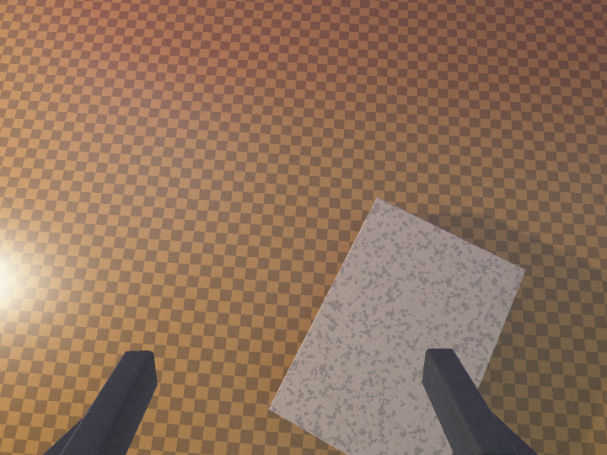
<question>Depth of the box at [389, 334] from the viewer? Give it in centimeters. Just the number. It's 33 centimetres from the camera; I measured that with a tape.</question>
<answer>33</answer>
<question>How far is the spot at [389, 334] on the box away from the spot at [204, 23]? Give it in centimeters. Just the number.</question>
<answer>39.7</answer>
